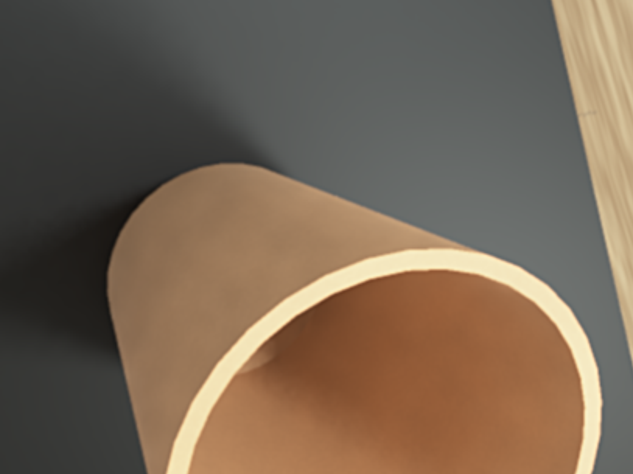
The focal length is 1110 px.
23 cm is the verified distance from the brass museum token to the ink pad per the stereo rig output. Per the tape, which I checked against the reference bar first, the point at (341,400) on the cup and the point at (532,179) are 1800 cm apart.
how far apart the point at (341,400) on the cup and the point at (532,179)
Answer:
1800 cm can't be right. It looks like about 7.6 cm.
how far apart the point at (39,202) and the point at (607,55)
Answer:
13.8 cm
